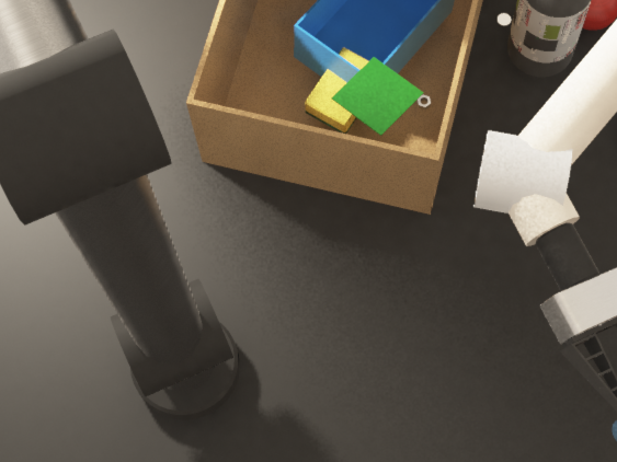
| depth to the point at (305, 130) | 148.7 centimeters |
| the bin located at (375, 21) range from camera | 169.2 centimeters |
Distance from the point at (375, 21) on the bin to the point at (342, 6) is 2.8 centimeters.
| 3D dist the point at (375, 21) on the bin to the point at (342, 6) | 2.8 centimeters |
